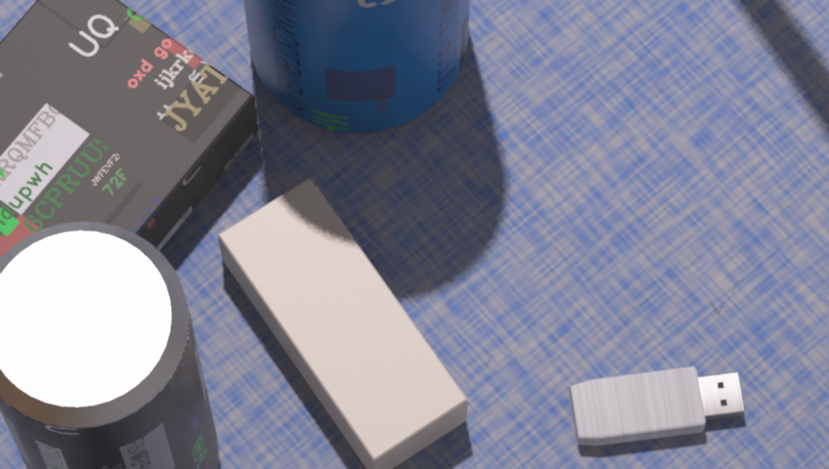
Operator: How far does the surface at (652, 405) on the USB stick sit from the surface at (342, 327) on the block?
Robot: 3.6 inches
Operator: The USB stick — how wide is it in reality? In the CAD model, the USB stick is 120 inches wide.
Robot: About 0.8 inches, going by the photo. Is 120 inches a typo?
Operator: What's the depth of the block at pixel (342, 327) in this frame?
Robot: 32.3 inches
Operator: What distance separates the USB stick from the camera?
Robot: 32.5 inches
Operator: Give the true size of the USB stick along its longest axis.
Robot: 1.9 inches
